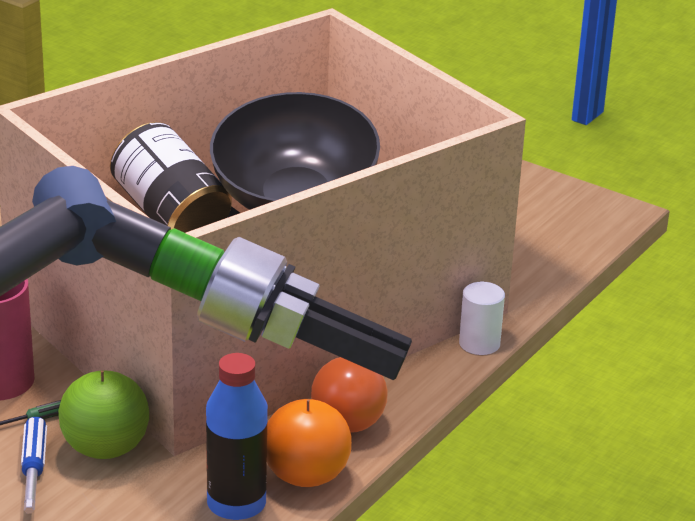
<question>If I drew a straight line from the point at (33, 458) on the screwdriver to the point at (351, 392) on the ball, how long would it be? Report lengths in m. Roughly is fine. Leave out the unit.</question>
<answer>0.3</answer>
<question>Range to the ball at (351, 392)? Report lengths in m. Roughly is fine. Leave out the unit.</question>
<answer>1.7</answer>
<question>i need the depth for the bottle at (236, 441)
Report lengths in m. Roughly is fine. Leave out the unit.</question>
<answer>1.6</answer>
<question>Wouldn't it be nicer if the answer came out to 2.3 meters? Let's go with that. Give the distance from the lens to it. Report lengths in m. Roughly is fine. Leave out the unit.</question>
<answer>1.6</answer>
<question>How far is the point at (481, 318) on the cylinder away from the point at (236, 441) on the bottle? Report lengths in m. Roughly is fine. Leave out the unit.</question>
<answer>0.3</answer>
